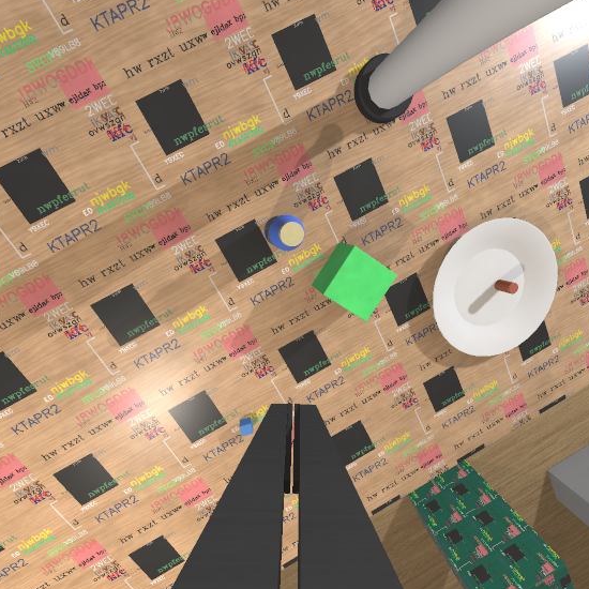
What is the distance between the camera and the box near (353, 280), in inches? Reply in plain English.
The camera is separated from the box near (353, 280) by 18.9 in.
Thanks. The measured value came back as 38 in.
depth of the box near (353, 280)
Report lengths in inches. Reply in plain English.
In camera coordinates, the box near (353, 280) has a depth of 38 in.
